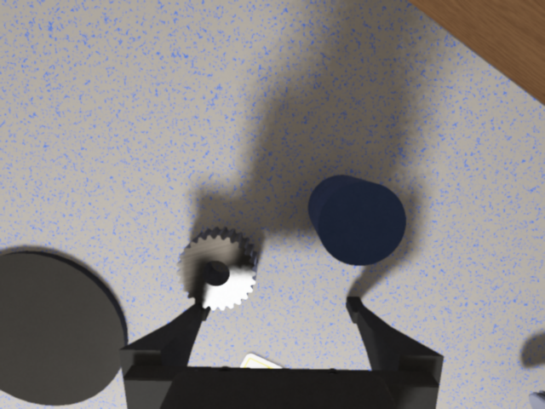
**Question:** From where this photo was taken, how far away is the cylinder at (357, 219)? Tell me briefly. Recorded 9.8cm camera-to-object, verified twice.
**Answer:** That's 9.8cm.

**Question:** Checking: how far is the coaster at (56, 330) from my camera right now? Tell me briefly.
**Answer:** It's 14.6cm away.

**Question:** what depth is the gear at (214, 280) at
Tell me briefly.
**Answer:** Depth: 13.1cm.

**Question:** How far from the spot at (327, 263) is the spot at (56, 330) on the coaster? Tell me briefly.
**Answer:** Straight line: 16.1cm.

